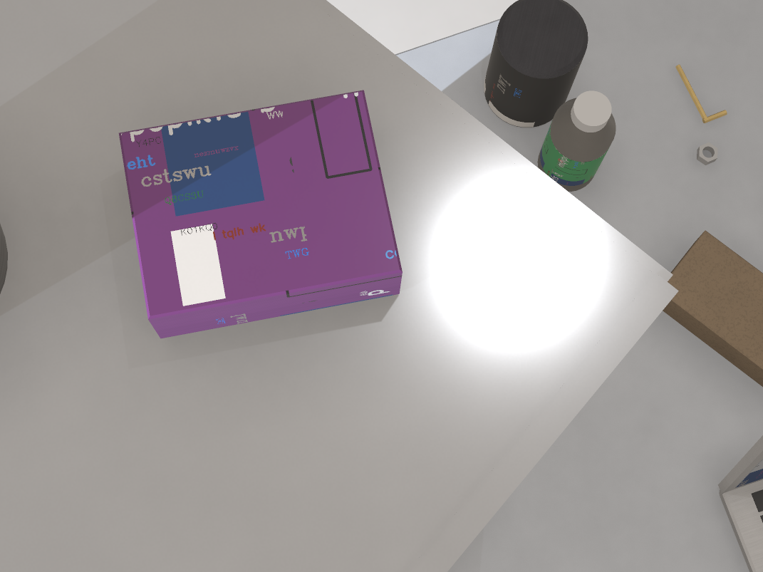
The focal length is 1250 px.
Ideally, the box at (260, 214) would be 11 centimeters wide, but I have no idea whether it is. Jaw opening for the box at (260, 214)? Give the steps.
Distance ≈ 40.1 cm
Endpoints: (135, 236), (384, 192)
Apparent size = √((384 - 135)² + (236 - 192)²) = 253 px
True size = distance · apparent size / focal length = 40.1 · 253 / 1250 = 8.1 cm
